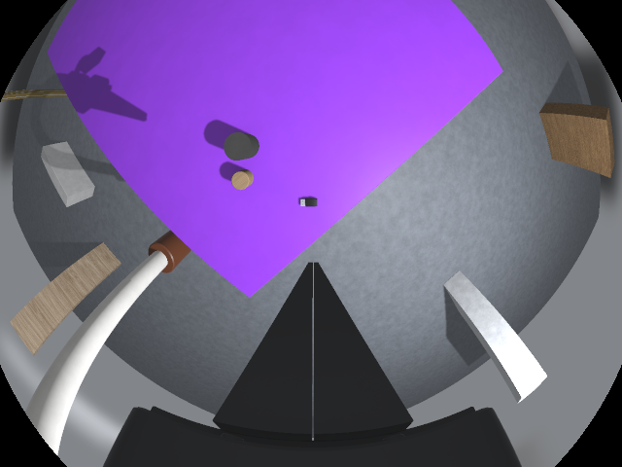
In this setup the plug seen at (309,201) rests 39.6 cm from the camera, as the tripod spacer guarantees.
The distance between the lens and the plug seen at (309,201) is 39.6 cm.
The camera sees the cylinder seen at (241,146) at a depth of 30.3 cm.
